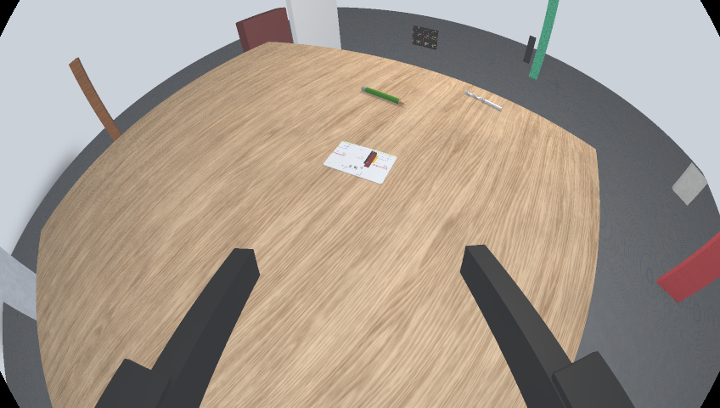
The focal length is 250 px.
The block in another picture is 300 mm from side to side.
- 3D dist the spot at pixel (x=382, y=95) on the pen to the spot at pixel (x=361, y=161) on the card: 171 mm
